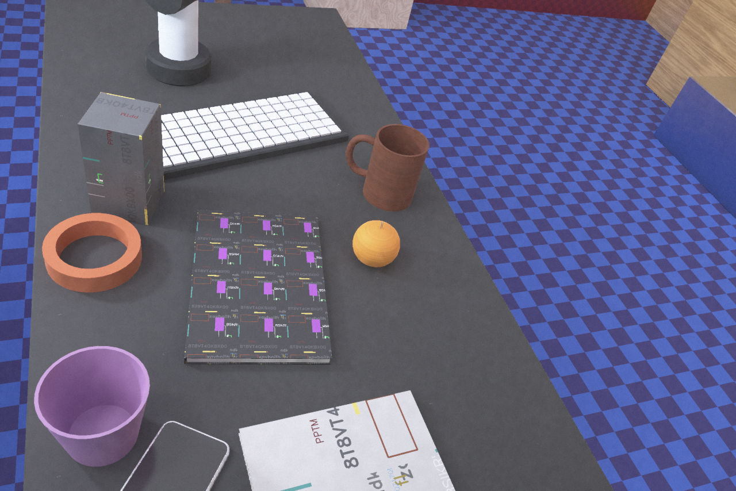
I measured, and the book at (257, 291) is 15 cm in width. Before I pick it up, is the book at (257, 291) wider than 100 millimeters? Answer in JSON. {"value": true}
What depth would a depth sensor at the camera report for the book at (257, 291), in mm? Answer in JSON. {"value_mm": 711}
